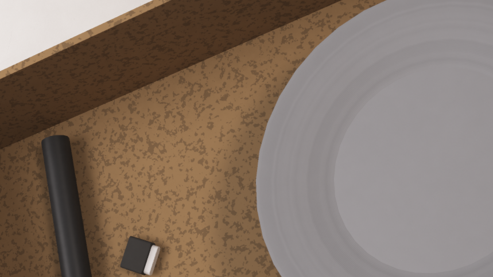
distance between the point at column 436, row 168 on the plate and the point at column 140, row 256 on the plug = 10.9 inches.
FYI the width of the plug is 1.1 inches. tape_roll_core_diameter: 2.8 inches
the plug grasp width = 1.1 inches.
